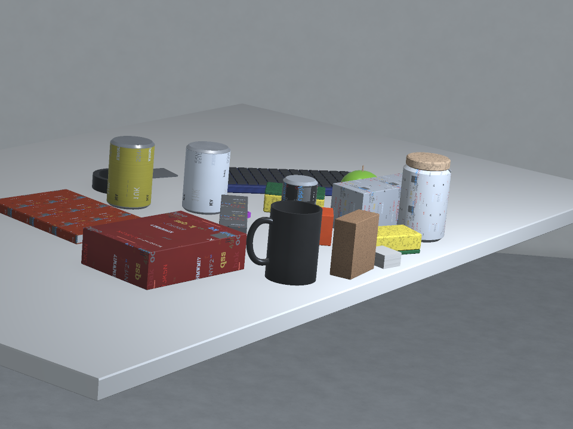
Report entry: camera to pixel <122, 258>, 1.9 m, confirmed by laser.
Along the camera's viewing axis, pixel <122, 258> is 1.9 m out.
